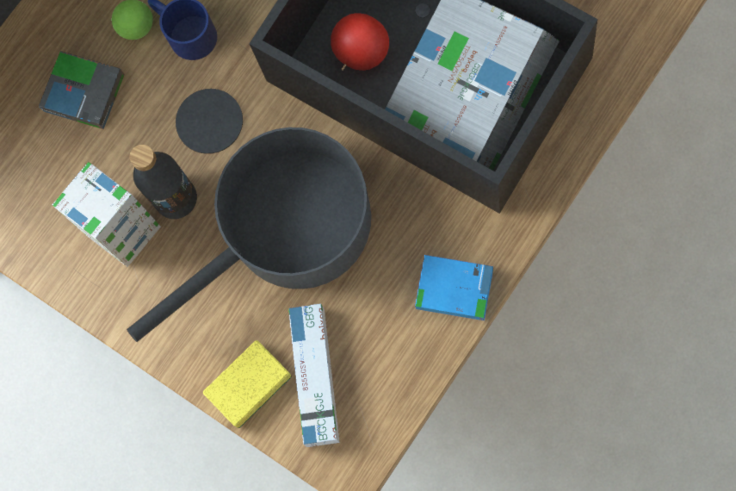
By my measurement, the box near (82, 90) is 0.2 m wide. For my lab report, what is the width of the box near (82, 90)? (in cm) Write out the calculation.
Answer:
True size = 20.0 cm (as stated)
Answer: 20.0 cm
